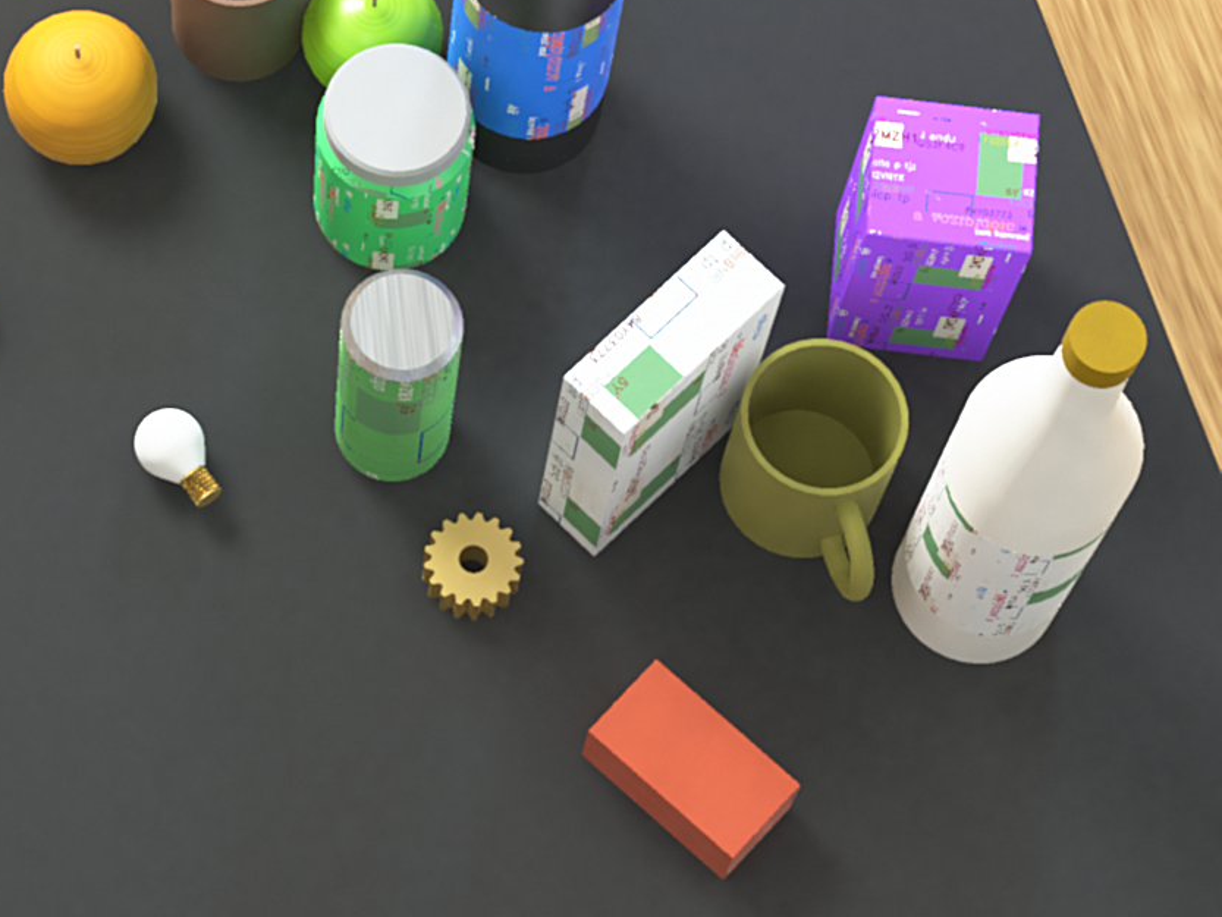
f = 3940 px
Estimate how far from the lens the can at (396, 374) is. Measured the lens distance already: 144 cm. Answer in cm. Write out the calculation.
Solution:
Distance from the camera = 144.0 cm (given)
No estimate is needed, so the answer is 144.0 cm.
